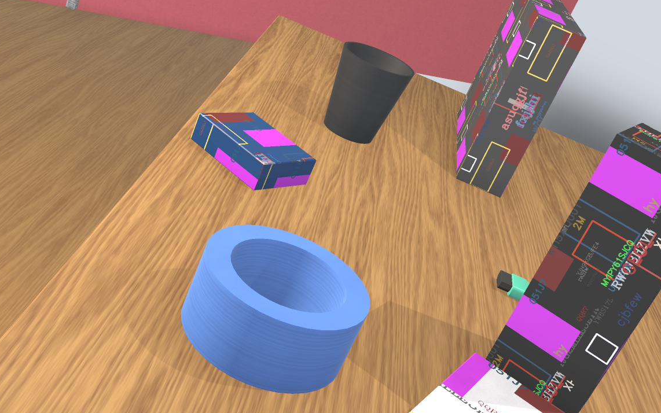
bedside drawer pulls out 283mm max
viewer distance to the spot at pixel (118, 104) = 3118mm
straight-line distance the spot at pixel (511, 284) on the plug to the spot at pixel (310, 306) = 237mm
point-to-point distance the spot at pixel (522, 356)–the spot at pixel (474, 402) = 64mm
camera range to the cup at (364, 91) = 886mm
